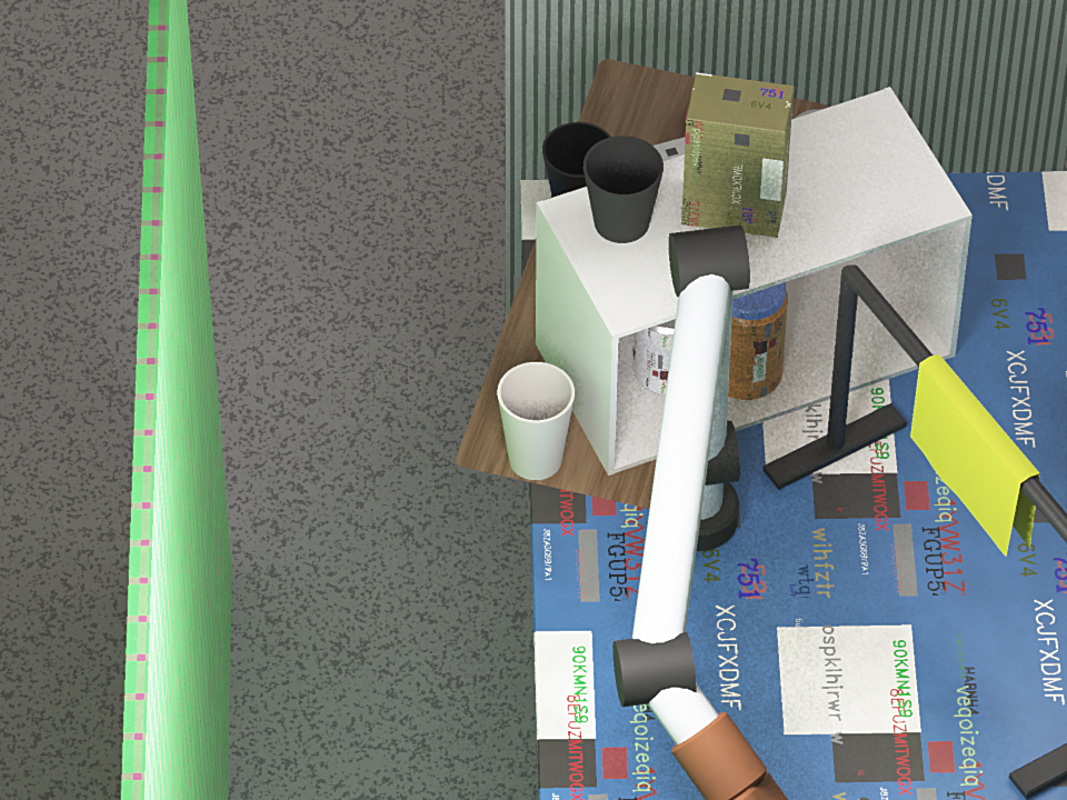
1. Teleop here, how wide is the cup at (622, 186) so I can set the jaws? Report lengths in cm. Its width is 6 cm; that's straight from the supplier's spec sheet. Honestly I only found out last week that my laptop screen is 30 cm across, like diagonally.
6 cm.
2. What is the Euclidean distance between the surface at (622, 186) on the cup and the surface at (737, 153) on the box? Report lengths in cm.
13 cm.
